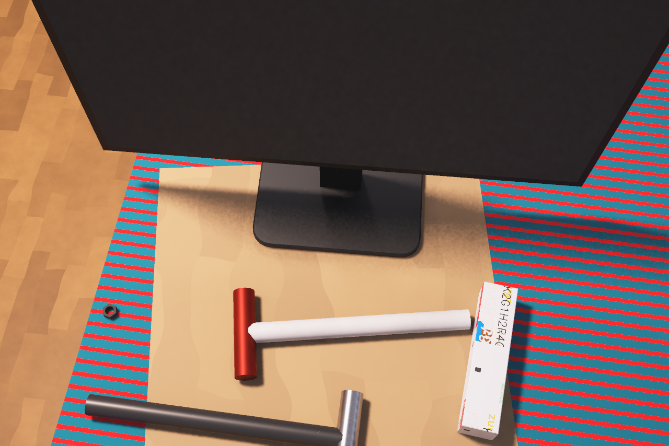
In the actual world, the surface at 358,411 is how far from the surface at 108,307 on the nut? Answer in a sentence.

The surface at 108,307 on the nut and the surface at 358,411 are 33.8 centimeters apart.

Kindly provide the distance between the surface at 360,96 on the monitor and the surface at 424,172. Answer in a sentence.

The straight-line distance between the surface at 360,96 on the monitor and the surface at 424,172 is 17.4 centimeters.

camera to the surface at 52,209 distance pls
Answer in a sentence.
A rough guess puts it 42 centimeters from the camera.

The depth of the surface at 52,209 is 210.7 centimeters.

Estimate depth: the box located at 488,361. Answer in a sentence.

Measured from the camera, the box located at 488,361 is 93.8 centimeters away.

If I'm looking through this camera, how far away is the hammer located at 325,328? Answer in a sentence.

The hammer located at 325,328 sits 96.8 centimeters from the camera.

